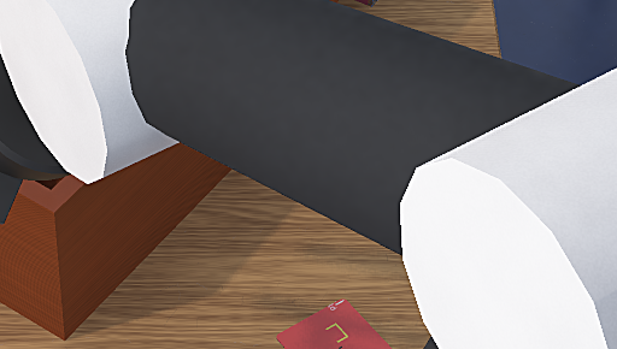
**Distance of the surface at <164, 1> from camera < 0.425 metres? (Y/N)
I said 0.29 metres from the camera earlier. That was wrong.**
N

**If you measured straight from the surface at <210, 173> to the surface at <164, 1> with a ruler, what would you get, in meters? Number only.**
0.548

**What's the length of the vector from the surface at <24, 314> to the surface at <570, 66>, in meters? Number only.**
1.213

